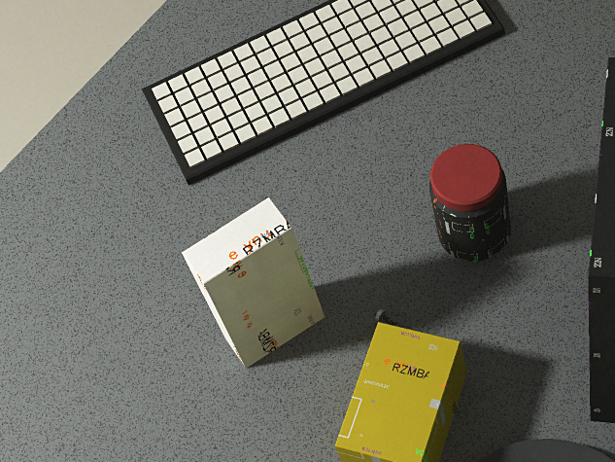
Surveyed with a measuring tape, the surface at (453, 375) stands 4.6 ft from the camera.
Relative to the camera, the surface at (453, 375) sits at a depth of 4.6 ft.
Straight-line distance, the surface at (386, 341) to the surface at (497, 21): 1.5 ft.
